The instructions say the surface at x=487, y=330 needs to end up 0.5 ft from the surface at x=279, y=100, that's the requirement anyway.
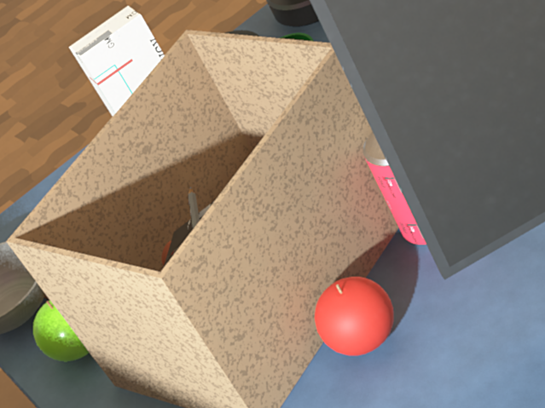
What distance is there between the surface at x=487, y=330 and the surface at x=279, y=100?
1.1 ft
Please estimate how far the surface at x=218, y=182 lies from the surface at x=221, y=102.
0.3 ft
